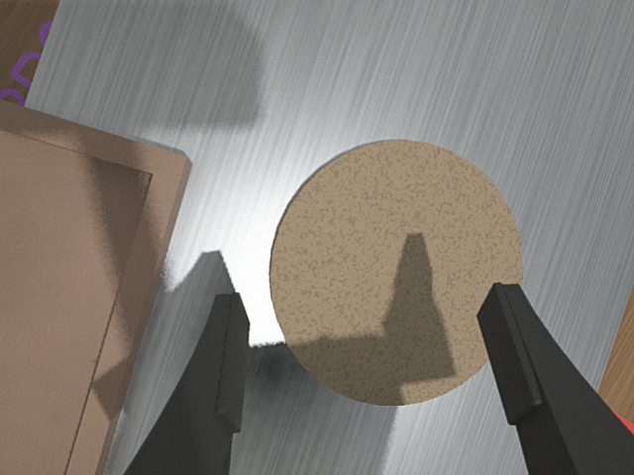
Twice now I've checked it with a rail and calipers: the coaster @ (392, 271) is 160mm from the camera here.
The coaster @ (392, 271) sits 160mm from the camera.
